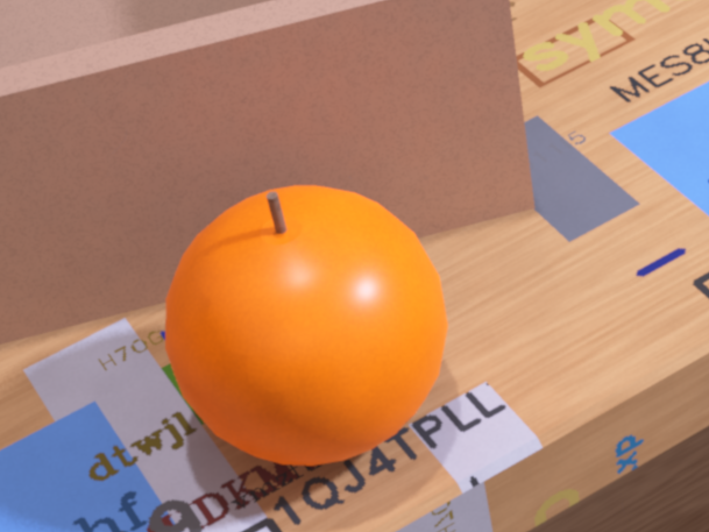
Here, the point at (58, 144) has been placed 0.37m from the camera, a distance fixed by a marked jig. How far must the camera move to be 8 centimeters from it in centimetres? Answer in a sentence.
That comes to 29 centimeters.

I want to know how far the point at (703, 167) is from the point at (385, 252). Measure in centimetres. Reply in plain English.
Straight-line distance, the point at (703, 167) to the point at (385, 252): 10.7 centimeters.

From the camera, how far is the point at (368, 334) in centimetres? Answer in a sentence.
The point at (368, 334) has a depth from the camera of 32.9 centimeters.

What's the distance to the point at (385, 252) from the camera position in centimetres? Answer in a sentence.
Along the camera's viewing axis, the point at (385, 252) is 33.7 centimeters out.

